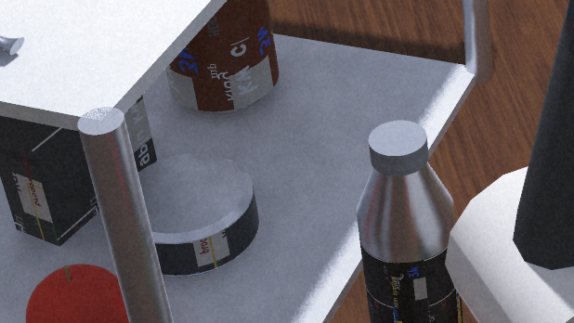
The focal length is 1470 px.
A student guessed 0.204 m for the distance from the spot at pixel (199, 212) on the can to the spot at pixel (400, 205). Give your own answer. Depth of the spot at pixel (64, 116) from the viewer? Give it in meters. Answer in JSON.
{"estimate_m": 0.614}
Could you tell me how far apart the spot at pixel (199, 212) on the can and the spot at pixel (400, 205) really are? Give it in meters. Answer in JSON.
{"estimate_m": 0.184}
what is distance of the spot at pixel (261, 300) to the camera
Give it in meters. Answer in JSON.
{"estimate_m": 0.881}
